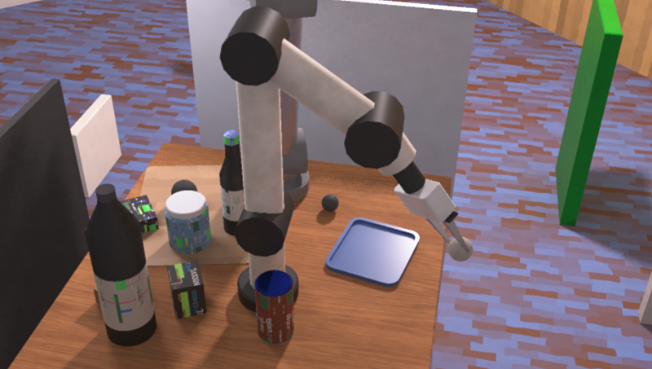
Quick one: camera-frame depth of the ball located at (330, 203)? Around 1.66 m.
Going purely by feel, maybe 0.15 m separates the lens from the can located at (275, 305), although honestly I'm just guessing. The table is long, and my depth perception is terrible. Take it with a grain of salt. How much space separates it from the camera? Around 1.31 m.
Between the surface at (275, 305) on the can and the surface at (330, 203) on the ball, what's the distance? Around 0.39 m.
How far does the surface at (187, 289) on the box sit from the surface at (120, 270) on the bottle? Around 0.16 m.
